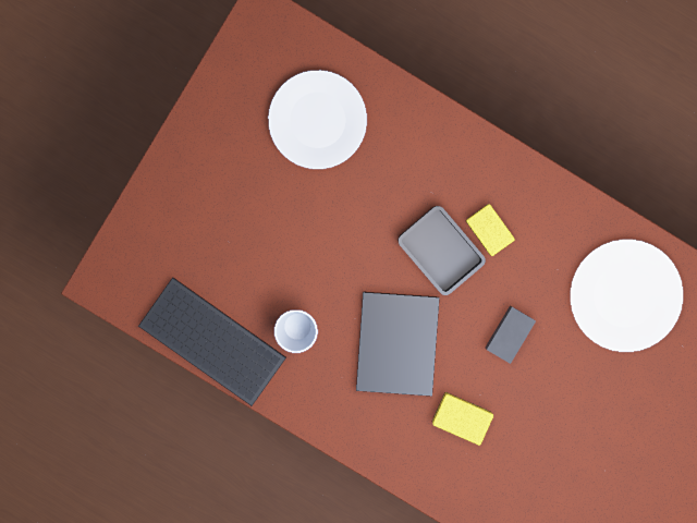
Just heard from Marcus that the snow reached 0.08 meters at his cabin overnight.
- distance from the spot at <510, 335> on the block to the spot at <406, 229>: 0.32 meters
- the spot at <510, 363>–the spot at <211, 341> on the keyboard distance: 0.64 meters
